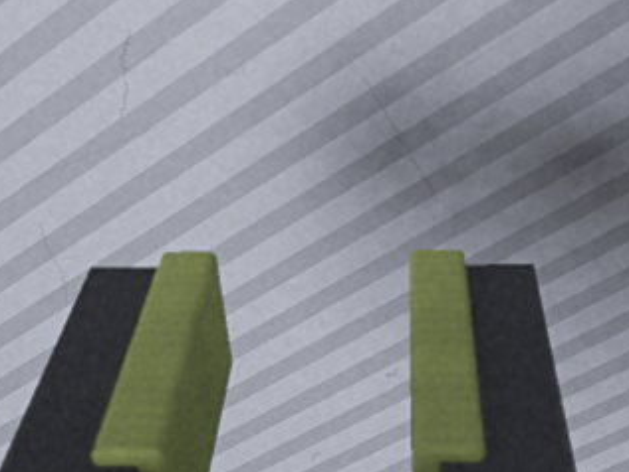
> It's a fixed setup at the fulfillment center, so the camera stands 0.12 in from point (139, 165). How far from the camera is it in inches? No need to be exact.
Roughly 7 in. The 0.12 in figure must have the wrong number or unit.
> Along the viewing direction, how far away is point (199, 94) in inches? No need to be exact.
About 6 in
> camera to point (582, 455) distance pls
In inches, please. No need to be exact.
About 8 in
